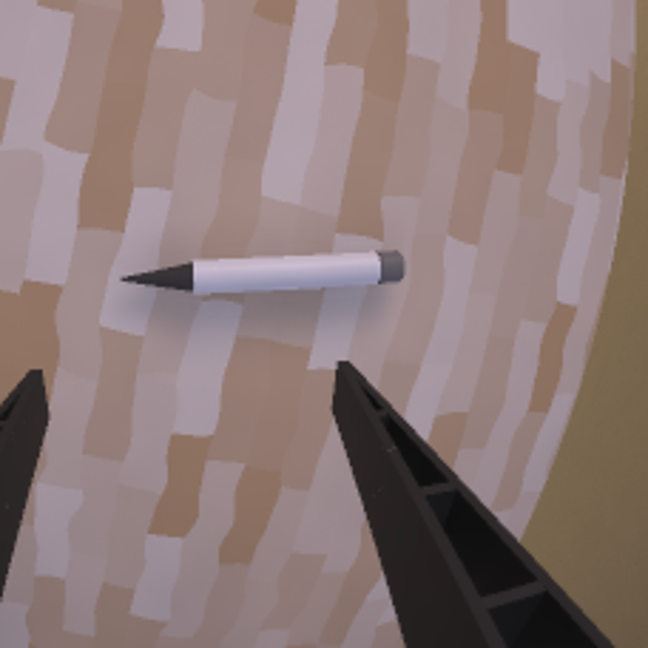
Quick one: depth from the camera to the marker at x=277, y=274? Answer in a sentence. Measured from the camera, the marker at x=277, y=274 is 19.2 cm away.
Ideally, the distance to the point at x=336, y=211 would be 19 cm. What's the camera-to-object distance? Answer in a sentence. Seen from the camera, the point at x=336, y=211 lies at a depth of 20.4 cm.
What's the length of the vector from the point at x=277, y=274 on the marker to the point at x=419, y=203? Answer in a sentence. A string stretched from the point at x=277, y=274 on the marker to the point at x=419, y=203 would measure 6.4 cm.
